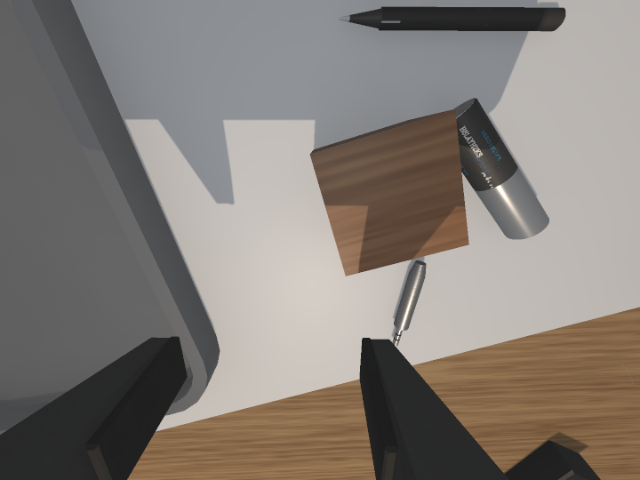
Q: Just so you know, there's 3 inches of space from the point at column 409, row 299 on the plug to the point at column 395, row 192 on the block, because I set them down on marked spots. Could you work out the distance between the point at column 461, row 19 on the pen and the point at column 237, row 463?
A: approx. 11.8 inches
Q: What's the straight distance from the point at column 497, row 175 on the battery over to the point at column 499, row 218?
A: approx. 0.9 inches
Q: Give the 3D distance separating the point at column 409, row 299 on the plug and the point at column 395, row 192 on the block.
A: 3 inches
